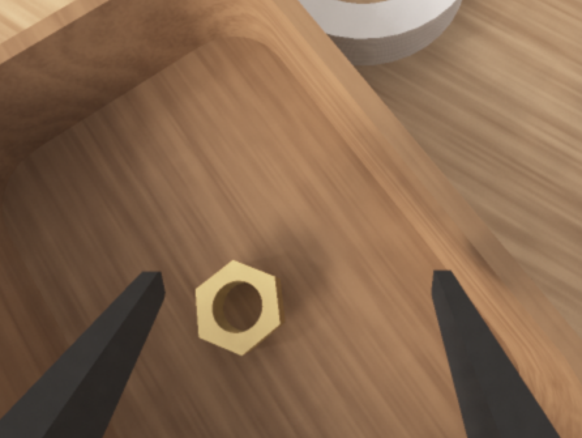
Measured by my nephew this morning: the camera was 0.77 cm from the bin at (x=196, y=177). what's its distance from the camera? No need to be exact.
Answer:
0.77 cm can't be right. It looks like about 21 cm.
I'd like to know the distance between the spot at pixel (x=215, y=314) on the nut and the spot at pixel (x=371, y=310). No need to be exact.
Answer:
~7 cm
